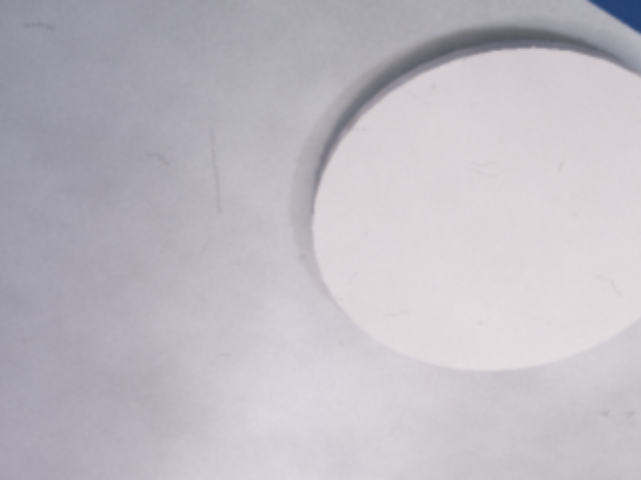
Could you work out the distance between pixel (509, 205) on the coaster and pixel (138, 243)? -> The straight-line distance between pixel (509, 205) on the coaster and pixel (138, 243) is 9.2 centimeters.
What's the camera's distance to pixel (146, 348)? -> Relative to the camera, pixel (146, 348) sits at a depth of 27.8 centimeters.
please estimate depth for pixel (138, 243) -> The depth at pixel (138, 243) is 25.7 centimeters.
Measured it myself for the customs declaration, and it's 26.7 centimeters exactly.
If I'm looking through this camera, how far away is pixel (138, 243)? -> Seen from the camera, pixel (138, 243) lies at a depth of 26.7 centimeters.
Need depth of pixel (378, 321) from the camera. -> The z-distance from the camera to pixel (378, 321) is 27.8 centimeters.
